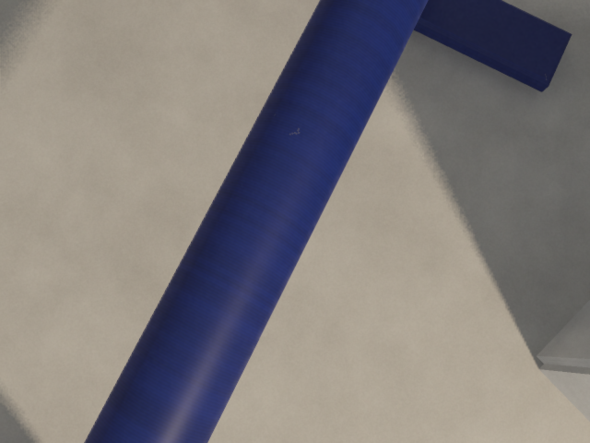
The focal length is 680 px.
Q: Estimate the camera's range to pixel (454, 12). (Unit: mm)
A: 327
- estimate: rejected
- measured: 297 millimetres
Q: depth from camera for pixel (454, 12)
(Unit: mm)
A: 297
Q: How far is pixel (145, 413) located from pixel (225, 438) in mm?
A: 169
